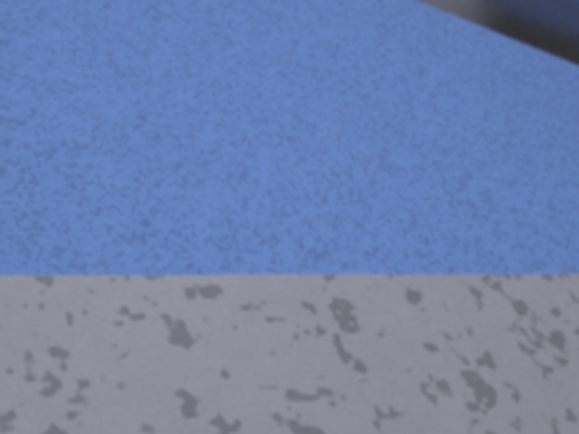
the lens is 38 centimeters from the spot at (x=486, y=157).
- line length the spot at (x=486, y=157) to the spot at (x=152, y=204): 18 centimeters
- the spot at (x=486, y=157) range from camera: 38 centimeters
